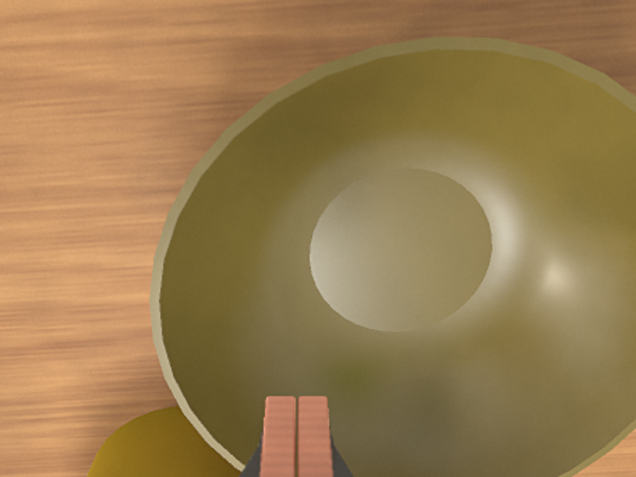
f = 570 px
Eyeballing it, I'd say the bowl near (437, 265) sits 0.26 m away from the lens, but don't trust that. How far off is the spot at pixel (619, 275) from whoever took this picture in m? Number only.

0.2

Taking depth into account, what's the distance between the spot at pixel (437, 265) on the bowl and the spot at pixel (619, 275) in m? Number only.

0.06

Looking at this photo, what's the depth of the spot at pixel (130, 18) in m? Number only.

0.19

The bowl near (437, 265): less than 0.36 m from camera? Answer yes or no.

Yes.

